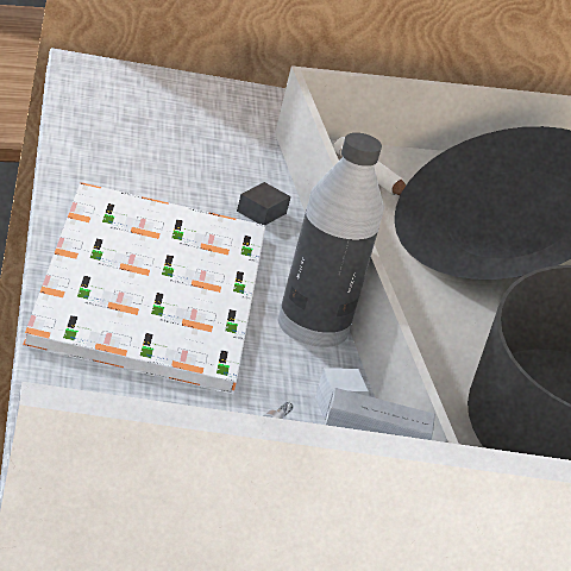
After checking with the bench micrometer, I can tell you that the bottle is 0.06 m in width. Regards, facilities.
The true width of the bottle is 0.06 m.
